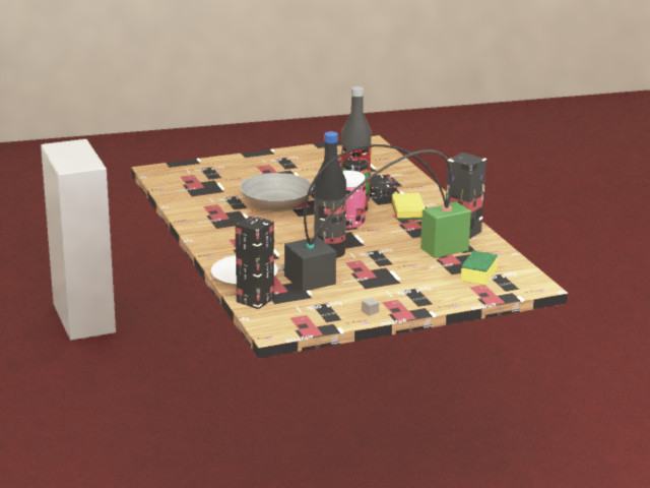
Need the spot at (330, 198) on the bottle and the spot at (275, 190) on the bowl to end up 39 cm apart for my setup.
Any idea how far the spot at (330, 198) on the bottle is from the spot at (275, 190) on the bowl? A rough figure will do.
Approx. 44 cm.

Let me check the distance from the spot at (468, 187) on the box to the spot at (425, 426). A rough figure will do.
Approx. 110 cm.

